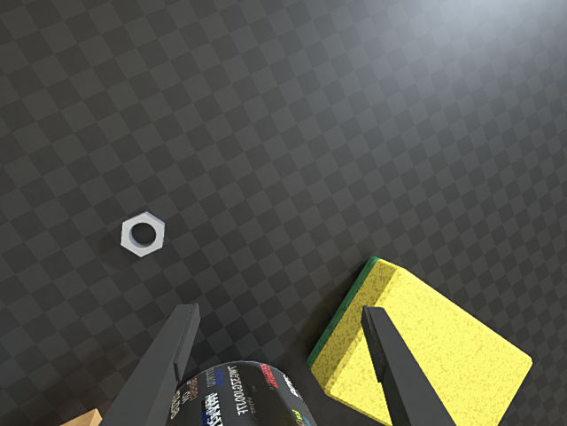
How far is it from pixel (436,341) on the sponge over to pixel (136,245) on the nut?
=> about 5.7 inches
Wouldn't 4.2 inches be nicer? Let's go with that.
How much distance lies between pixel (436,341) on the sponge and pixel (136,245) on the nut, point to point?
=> about 5.7 inches
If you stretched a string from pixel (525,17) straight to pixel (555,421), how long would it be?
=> about 10.1 inches
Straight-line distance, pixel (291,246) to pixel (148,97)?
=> about 3.7 inches
